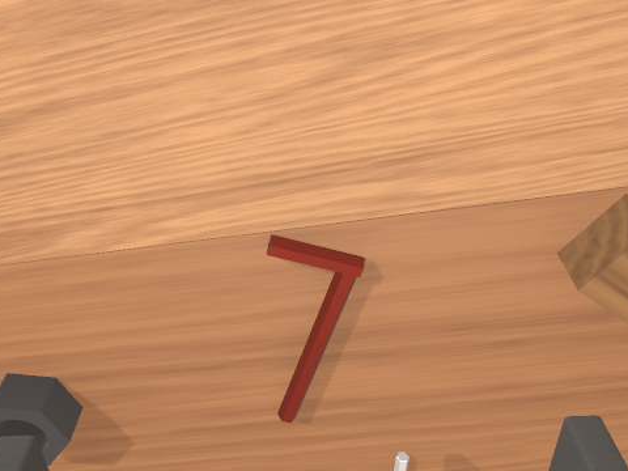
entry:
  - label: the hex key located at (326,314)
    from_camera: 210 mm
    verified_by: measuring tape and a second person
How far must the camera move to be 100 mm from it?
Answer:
110 mm
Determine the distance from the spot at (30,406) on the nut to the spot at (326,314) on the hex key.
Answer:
113 mm
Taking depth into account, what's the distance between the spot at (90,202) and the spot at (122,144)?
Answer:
24 mm
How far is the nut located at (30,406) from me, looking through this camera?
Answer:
223 mm
